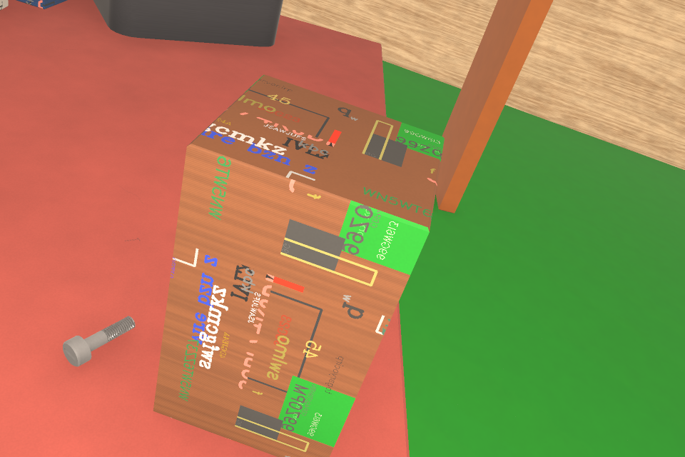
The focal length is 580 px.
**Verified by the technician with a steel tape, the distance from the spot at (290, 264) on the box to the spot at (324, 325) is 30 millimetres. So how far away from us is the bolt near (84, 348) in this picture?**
279 millimetres

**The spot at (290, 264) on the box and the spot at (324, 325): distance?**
30 millimetres

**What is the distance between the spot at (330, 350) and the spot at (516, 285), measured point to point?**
2154 millimetres

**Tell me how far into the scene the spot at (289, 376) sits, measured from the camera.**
242 millimetres

